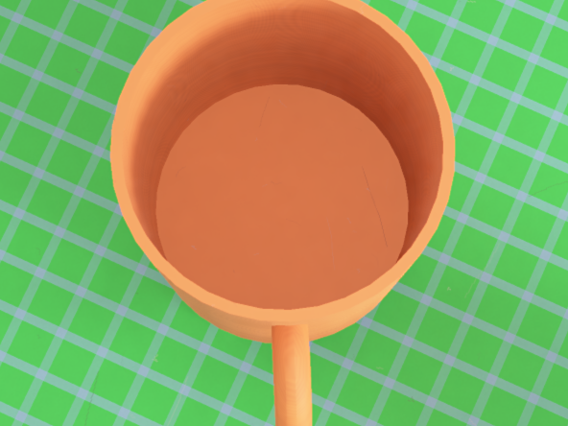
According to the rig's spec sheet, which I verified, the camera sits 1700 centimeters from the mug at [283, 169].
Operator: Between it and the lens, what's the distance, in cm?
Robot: 1700 centimeters can't be right. It looks like about 47.4 centimeters.
